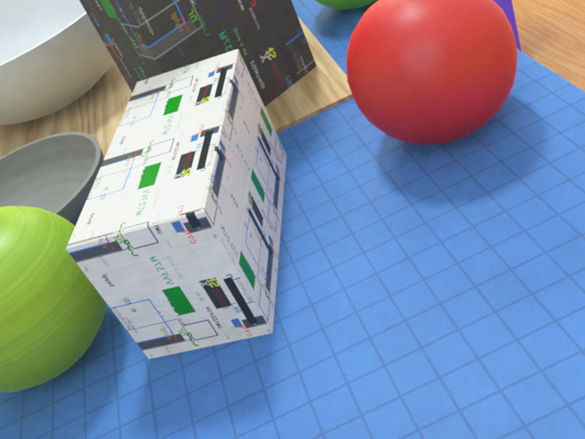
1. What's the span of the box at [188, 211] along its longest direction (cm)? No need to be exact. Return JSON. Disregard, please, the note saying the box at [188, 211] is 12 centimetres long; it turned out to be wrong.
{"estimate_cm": 14}
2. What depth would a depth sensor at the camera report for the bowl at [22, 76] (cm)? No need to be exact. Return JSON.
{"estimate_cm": 49}
